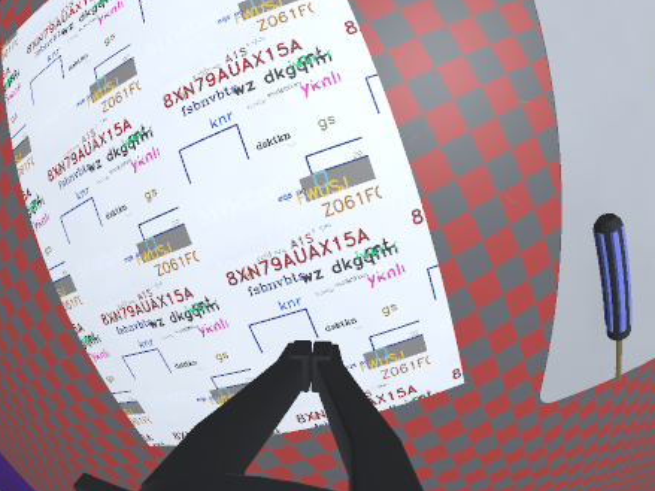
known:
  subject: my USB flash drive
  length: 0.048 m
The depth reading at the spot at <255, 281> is 0.149 m.
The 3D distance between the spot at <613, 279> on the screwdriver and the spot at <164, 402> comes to 0.262 m.
